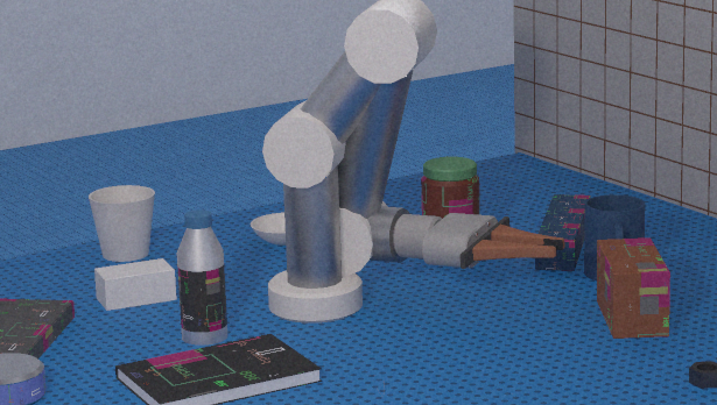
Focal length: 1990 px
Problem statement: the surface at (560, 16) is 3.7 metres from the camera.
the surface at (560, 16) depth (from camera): 3.7 metres
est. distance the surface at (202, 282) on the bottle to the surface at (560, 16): 1.1 metres
